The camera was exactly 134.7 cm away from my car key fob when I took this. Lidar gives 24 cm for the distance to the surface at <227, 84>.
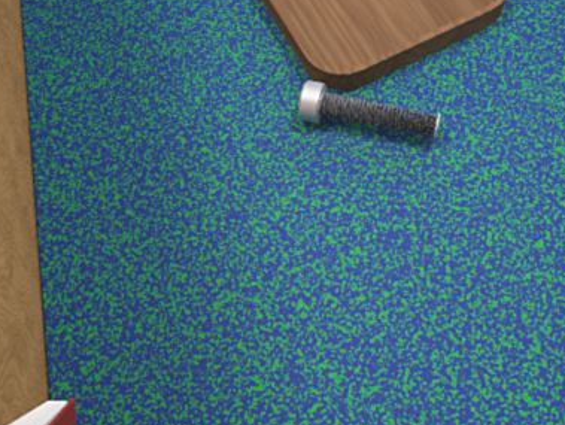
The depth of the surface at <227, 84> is 24 cm.
